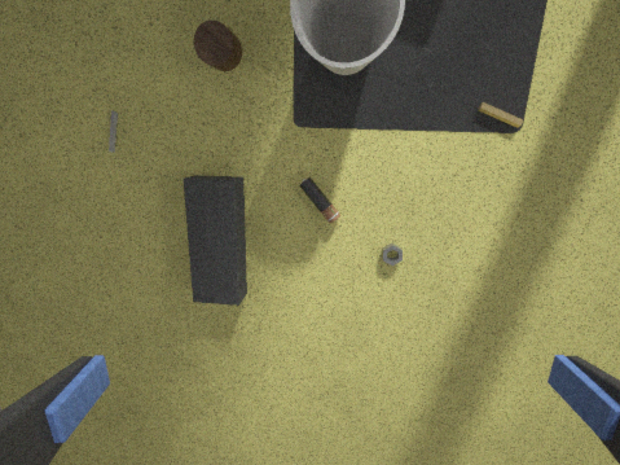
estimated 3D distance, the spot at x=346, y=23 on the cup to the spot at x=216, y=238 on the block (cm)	23.1
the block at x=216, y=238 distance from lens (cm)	33.3
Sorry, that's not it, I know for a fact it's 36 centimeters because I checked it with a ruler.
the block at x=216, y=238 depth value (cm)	36
